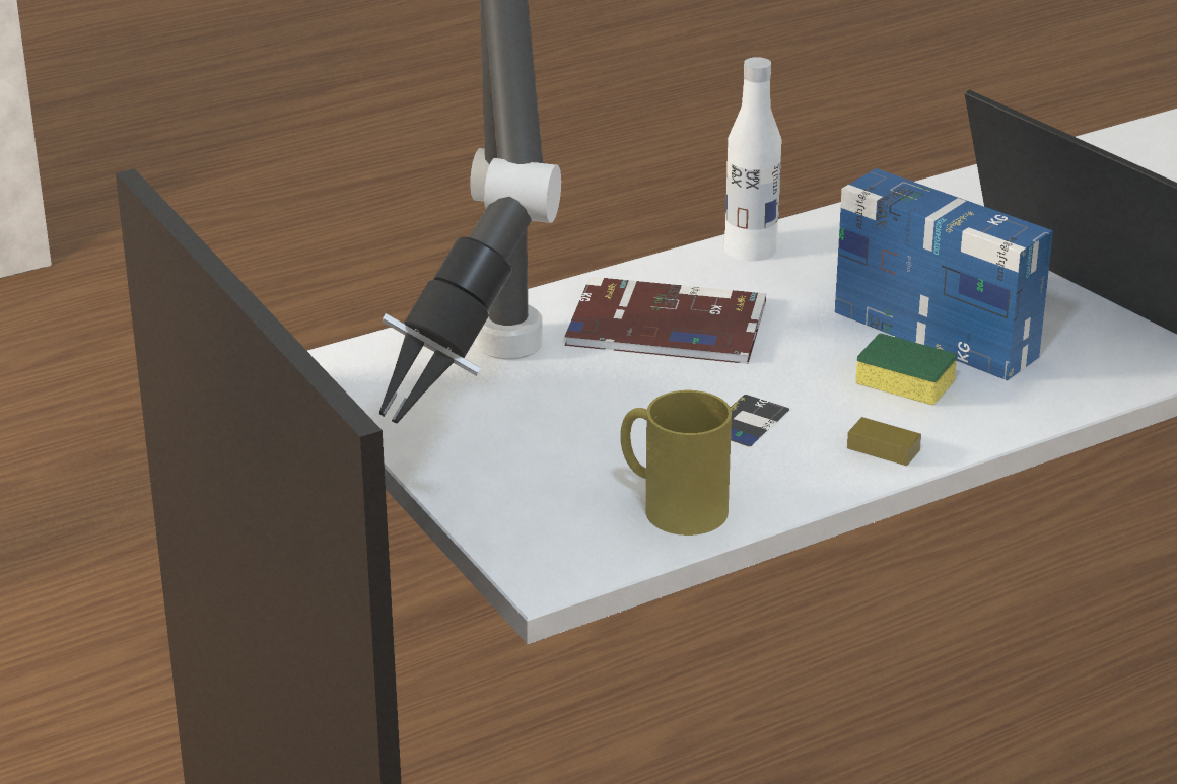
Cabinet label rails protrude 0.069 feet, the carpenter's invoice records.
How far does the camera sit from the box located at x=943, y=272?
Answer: ~8.4 feet
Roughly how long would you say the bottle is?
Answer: ~0.8 feet
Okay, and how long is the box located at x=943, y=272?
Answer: ~0.8 feet
